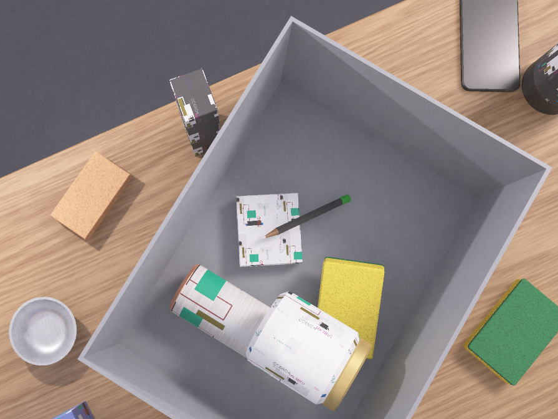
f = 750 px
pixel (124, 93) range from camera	1742 mm
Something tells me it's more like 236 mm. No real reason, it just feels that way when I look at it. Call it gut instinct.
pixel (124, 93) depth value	1742 mm
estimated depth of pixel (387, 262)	953 mm
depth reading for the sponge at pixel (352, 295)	884 mm
